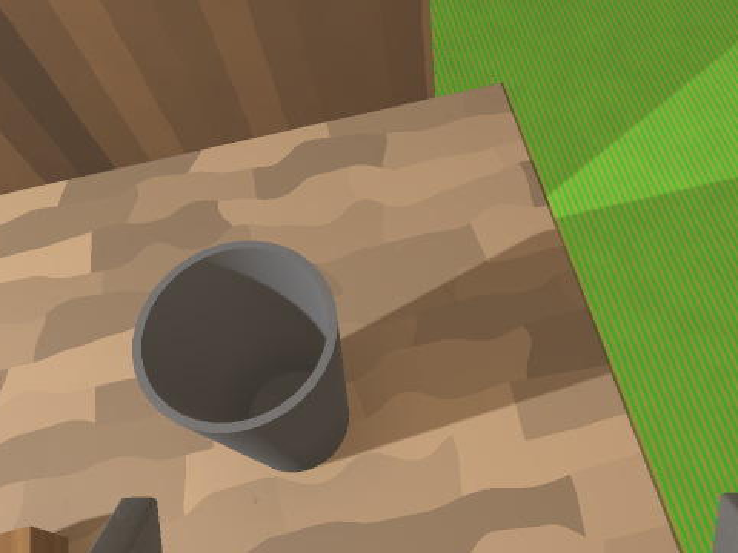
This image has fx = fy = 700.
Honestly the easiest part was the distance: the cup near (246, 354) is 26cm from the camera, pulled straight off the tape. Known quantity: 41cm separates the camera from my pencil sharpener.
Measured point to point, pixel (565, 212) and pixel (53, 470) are 87cm apart.
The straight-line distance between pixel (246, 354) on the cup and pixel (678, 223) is 89cm.
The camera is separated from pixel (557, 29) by 120cm.
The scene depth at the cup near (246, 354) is 26cm.
